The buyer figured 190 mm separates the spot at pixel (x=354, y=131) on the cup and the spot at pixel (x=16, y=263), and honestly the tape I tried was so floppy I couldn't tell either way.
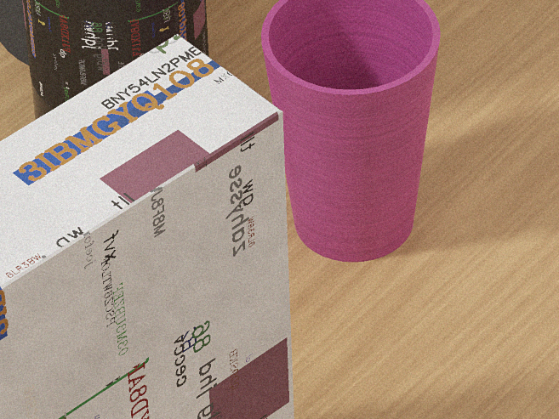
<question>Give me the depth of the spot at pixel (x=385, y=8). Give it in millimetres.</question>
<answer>1397 mm.</answer>
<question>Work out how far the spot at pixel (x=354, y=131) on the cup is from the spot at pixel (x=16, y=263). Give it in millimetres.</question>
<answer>266 mm.</answer>
